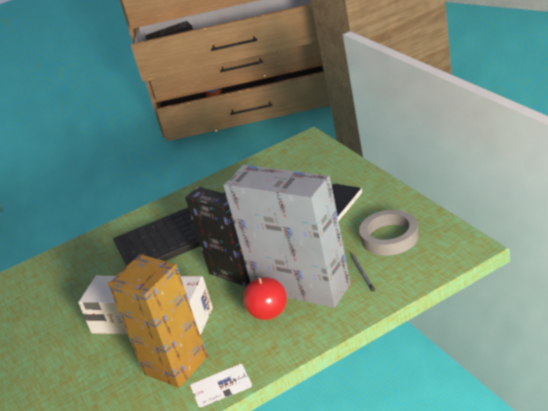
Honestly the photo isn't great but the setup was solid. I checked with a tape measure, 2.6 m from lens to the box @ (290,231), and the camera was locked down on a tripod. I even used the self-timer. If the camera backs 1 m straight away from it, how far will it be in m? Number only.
3.6
